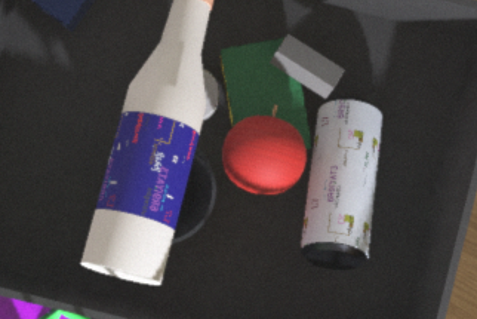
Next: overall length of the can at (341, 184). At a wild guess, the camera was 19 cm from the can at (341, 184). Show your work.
Depth: about 86.3 cm
Opposite edges: (332, 269), (351, 98)
Size in the image = sqrt((351 - 332)^2 + (269 - 98)^2) = 172 px
Focal length: about 1070 px
Actual size = depth * size in the image / focal length = 86.3 * 172 / 1070 = 13.9 cm
